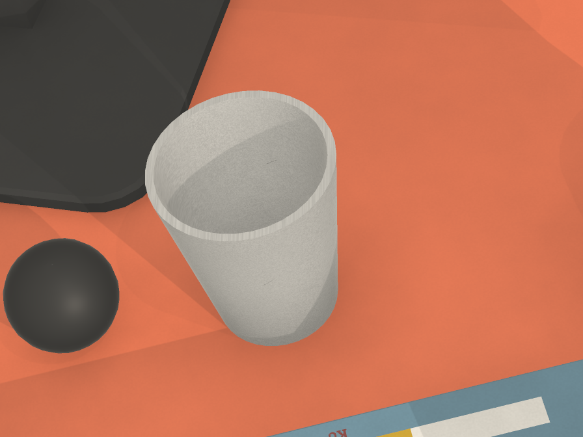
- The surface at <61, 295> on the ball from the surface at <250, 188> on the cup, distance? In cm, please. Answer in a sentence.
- Going straight from the surface at <61, 295> on the ball to the surface at <250, 188> on the cup covers 8 cm.
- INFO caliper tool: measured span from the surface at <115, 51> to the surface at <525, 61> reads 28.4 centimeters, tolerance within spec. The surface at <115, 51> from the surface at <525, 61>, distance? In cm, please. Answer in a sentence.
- From the surface at <115, 51> to the surface at <525, 61> it is 28.4 cm.
